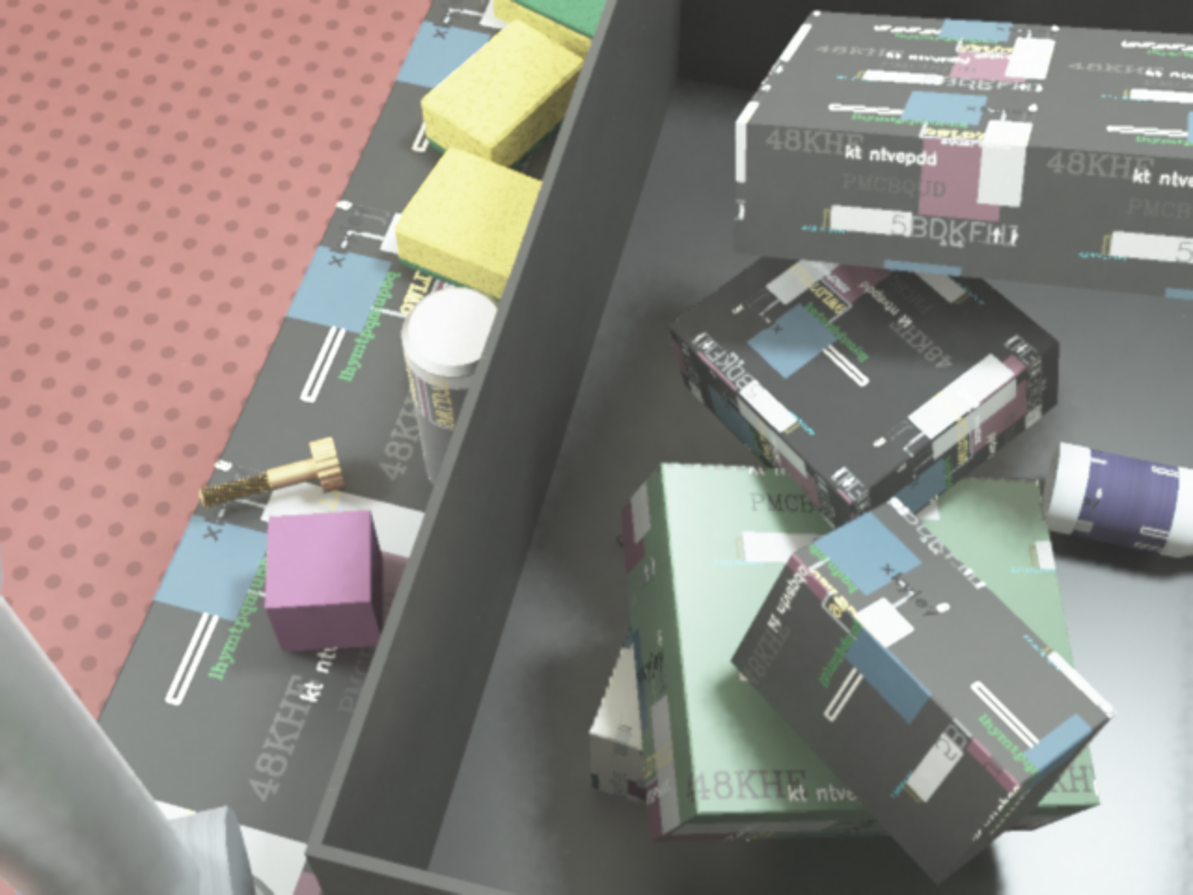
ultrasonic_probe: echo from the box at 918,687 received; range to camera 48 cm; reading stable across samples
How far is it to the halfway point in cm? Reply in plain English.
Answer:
That comes to 24 centimetres.
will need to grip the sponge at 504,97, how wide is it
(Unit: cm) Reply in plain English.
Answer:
6.8 centimetres
